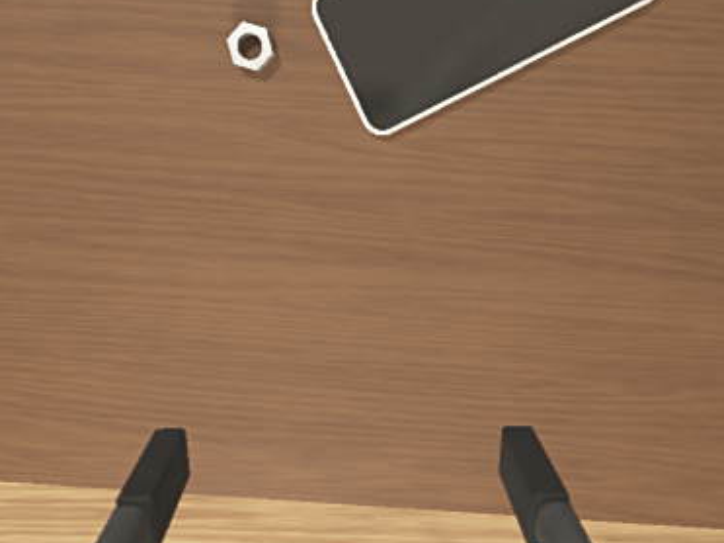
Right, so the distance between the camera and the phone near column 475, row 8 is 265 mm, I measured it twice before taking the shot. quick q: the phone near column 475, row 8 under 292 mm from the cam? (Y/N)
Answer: Y
